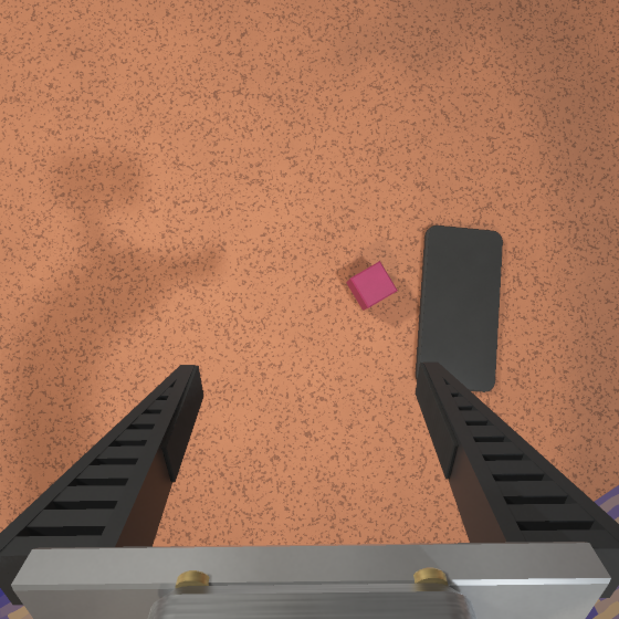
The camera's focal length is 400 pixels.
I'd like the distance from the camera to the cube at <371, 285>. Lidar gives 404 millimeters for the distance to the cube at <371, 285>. 404 millimeters.
